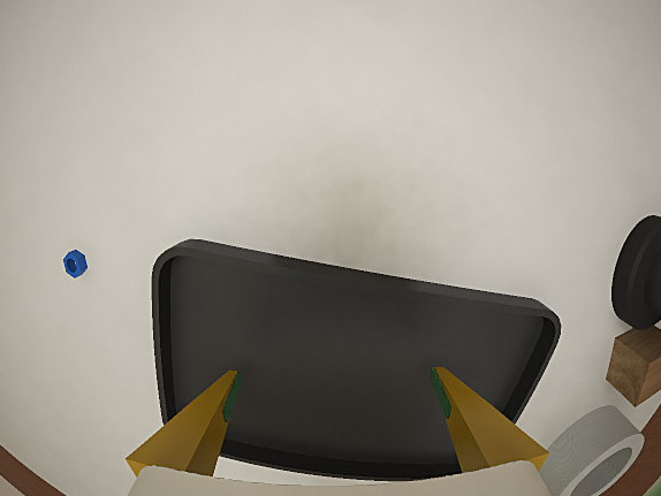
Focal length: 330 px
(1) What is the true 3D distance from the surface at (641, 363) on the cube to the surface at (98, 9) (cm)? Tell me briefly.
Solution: It comes to 46.1 centimetres.
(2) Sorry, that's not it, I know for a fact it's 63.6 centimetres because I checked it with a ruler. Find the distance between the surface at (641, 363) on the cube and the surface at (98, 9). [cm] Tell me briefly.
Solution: I get 63.6 centimetres.
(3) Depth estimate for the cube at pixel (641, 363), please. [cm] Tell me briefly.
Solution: That's 21.5 centimetres.
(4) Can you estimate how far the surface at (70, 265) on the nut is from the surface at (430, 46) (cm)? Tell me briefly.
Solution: 36.4 centimetres
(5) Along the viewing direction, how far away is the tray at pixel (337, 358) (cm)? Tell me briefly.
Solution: That's 26 centimetres.
